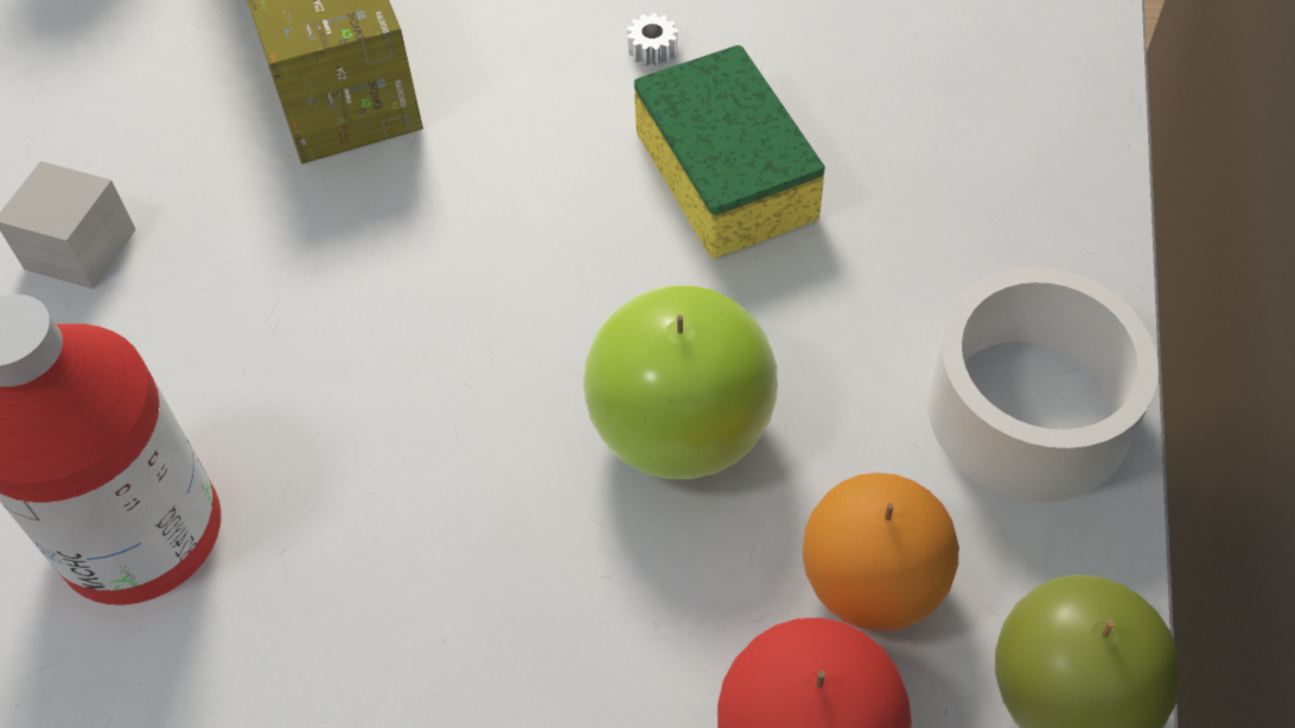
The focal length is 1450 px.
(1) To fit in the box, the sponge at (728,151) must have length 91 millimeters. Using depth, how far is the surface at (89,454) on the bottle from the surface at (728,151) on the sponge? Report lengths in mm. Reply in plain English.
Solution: My estimate is 317 mm.
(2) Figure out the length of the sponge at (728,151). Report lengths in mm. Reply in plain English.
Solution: close to 102 mm
